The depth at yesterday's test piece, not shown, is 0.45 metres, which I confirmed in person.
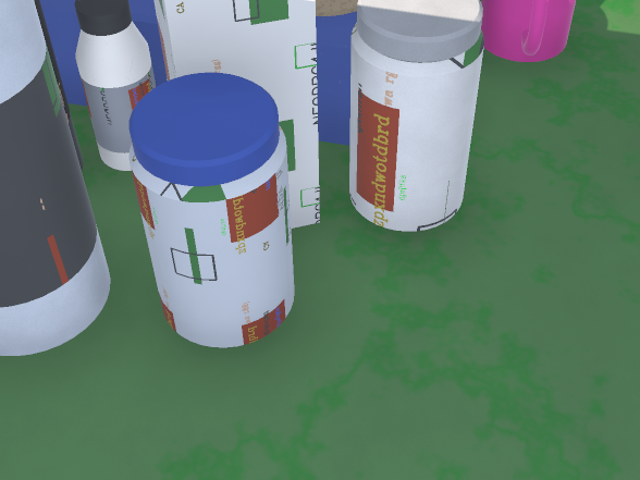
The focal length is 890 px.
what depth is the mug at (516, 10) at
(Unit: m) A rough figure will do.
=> 0.62 metres.
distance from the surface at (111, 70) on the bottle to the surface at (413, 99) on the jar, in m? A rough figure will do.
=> 0.18 metres.
